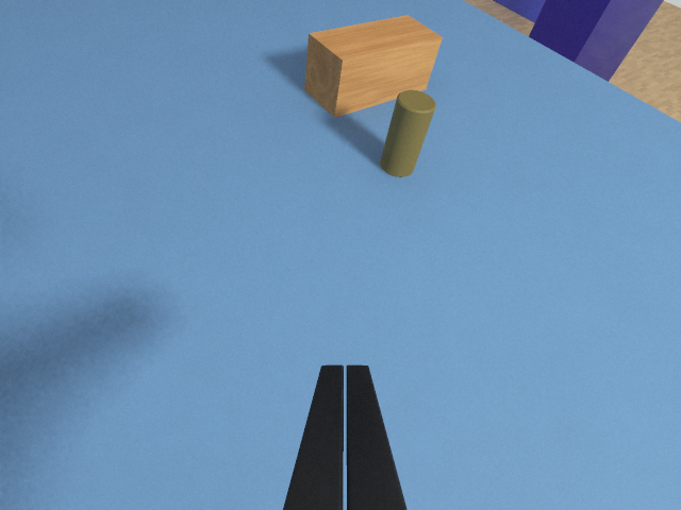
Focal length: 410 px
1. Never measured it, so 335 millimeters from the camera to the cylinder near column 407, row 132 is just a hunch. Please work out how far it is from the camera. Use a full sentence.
Measured from the camera, the cylinder near column 407, row 132 is 264 millimeters away.
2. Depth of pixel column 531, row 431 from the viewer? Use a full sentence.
The camera sees pixel column 531, row 431 at a depth of 193 millimeters.
